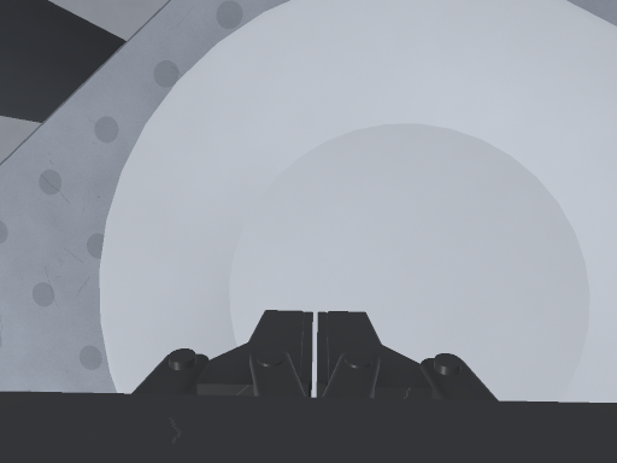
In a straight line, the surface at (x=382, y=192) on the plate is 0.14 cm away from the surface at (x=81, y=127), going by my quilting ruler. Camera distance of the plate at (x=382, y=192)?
About 0.228 m.
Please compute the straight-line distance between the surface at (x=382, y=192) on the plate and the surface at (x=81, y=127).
0.14 cm can't be right. It looks like about 0.142 m.
